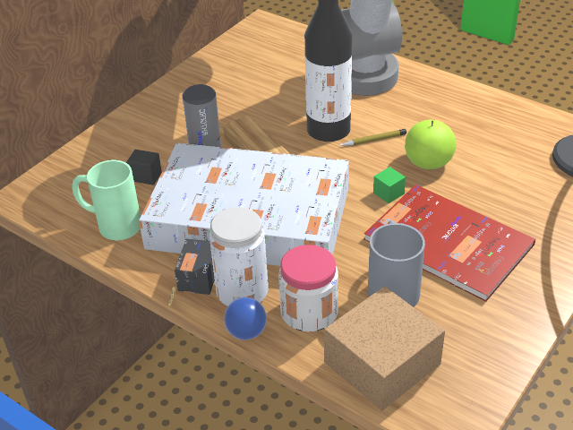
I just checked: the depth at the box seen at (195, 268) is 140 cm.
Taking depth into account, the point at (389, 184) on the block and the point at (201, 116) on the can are 35.1 cm apart.
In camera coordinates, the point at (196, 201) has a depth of 149.4 cm.
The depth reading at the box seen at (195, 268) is 140 cm.
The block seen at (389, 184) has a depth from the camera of 155.1 cm.
